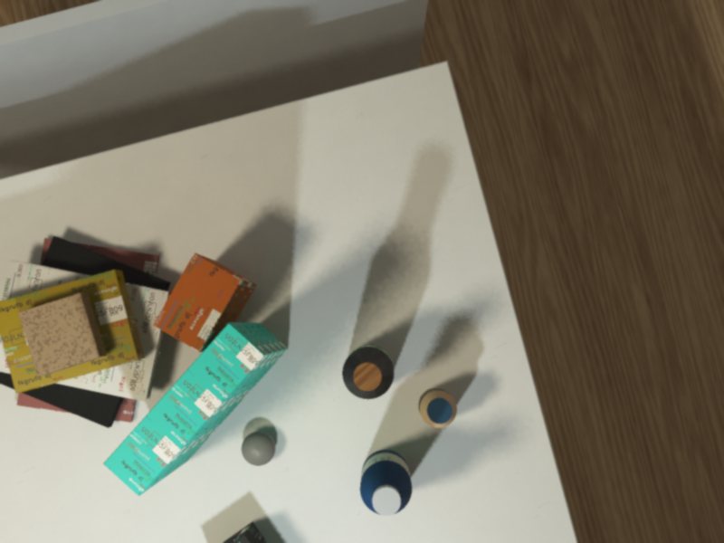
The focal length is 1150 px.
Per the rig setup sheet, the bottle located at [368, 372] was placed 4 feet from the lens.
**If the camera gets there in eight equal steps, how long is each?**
Going by the figure you gave, it's 0.5 feet.

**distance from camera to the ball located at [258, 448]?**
4.6 feet from the camera.

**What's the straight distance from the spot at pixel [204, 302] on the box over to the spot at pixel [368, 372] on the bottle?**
Straight line: 0.7 feet.

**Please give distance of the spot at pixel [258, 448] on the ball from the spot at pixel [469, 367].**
0.9 feet

